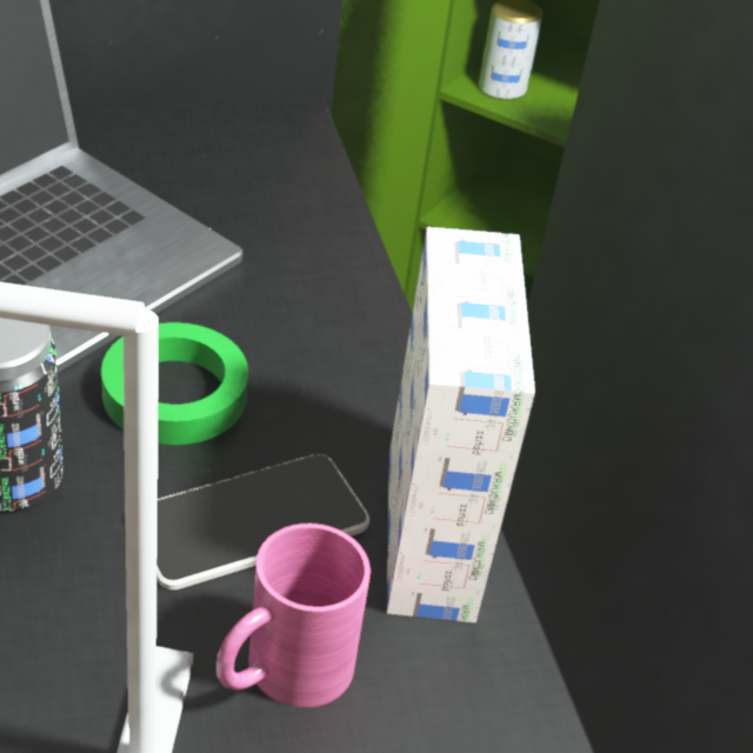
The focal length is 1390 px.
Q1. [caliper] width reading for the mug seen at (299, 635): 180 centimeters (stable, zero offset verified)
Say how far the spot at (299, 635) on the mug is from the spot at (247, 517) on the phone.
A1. 16.1 centimeters.

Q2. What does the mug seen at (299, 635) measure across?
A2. That 180 centimeters doesn't fit this picture. I'd estimate 6.5 centimeters.

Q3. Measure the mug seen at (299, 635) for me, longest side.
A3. 11.1 centimeters.

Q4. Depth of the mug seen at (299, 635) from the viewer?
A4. 80.9 centimeters.

